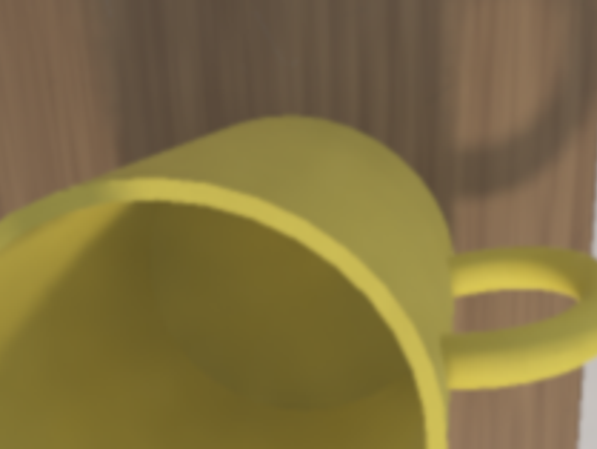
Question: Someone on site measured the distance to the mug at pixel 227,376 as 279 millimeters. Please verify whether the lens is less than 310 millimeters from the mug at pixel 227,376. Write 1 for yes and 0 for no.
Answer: 1

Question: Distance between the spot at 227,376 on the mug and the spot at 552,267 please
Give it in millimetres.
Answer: 124

